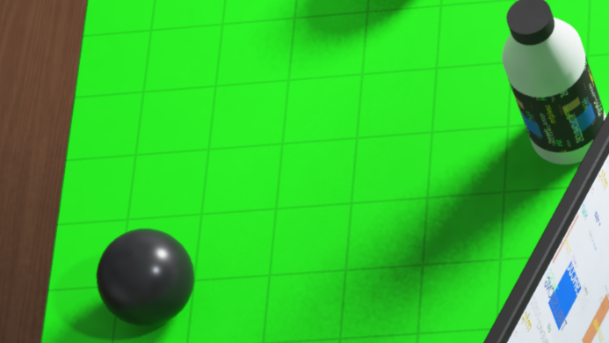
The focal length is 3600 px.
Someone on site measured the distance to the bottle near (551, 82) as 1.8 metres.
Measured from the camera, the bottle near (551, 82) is 1.8 metres away.
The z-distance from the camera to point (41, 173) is 2.75 metres.
